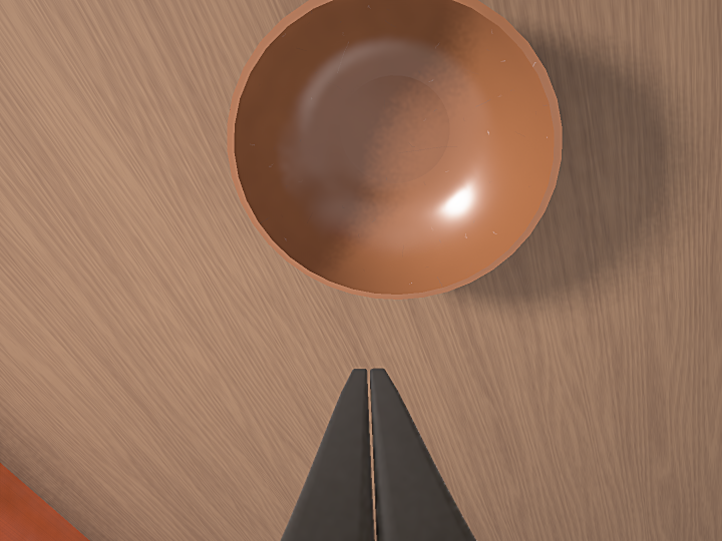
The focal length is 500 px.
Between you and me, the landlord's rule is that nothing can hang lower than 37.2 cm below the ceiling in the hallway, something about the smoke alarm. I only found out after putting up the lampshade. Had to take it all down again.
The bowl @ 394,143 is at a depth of 24.7 cm.
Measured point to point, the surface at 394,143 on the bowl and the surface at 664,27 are 12.3 cm apart.
